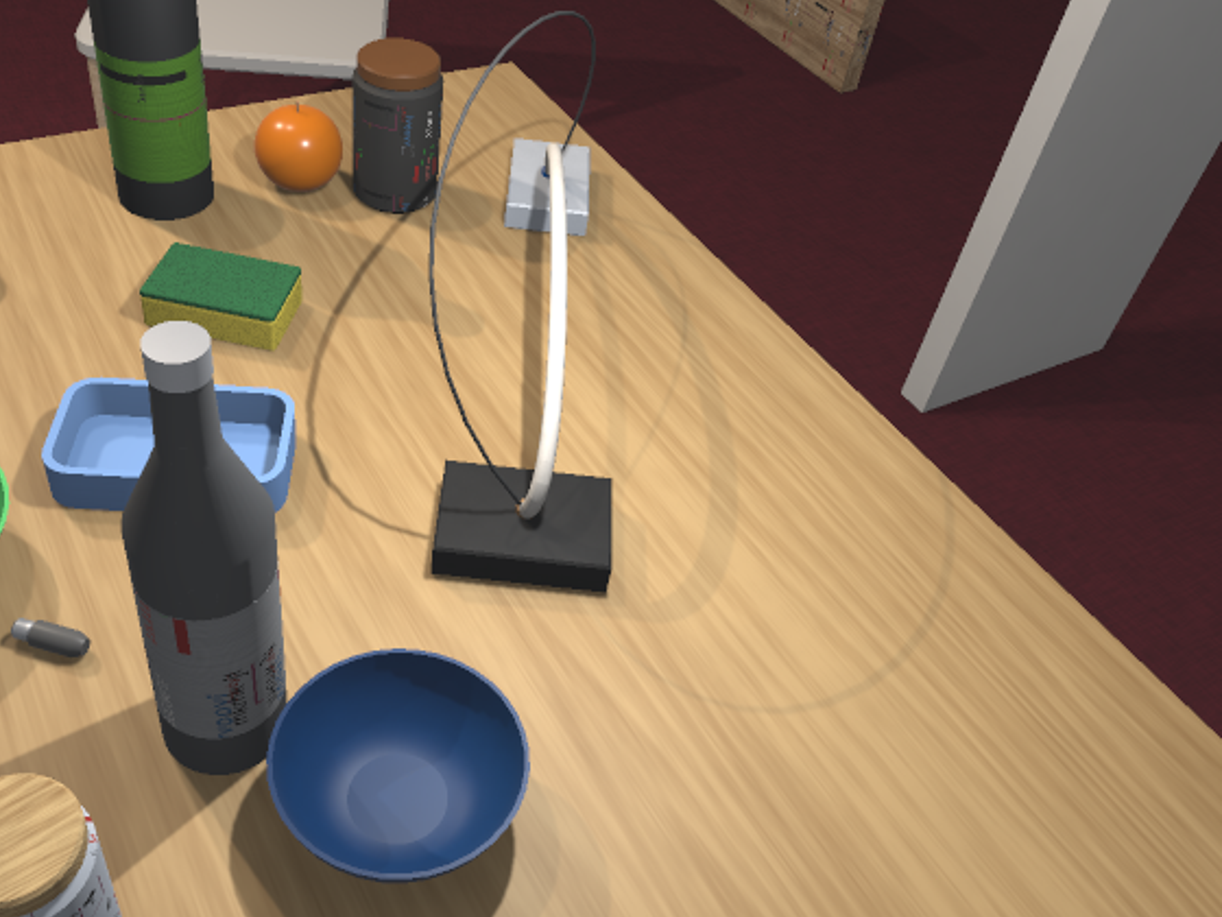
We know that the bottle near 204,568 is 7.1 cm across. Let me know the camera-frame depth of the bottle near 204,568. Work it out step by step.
Actual span = 7.1 cm (from the question)
Edge pixels: (128, 554), (275, 540)
Span in the image = sqrt((275 - 128)**2 + (554 - 540)**2) = 148 px
Focal length ~ 1190 px
Depth = focal length * actual span / span in the image = 1190 * 7.1 / 148 = 57.1 cm
